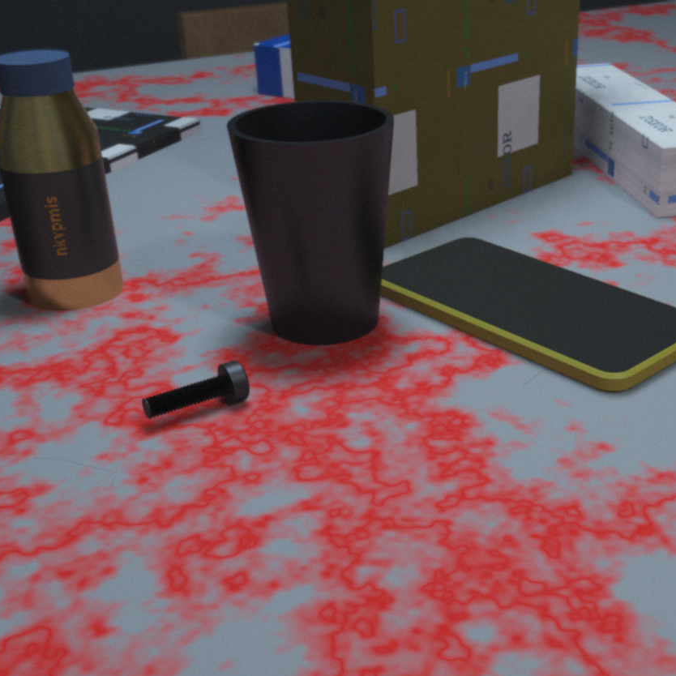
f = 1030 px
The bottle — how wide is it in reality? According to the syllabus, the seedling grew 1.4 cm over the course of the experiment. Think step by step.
Depth ≈ 44.2 cm
Endpoints: (3, 188), (104, 170)
Apparent size = √((104 − 3)² + (188 − 170)²) = 103 px
Physical size = depth × apparent size / focal length = 44.2 × 103 / 1030 = 4.4 cm
